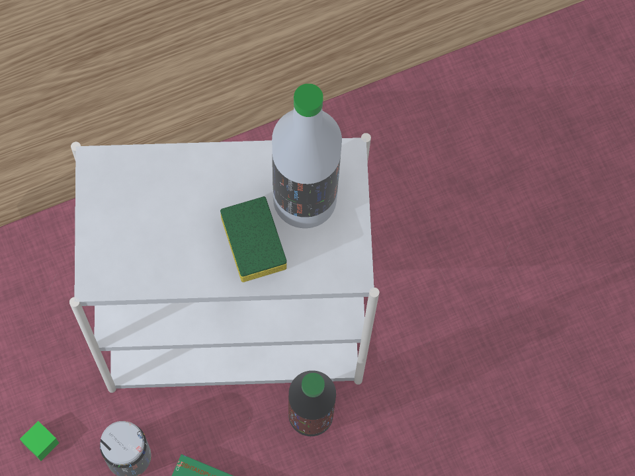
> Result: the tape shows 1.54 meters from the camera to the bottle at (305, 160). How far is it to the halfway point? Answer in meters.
Going by the figure you gave, it's 0.77 meters.
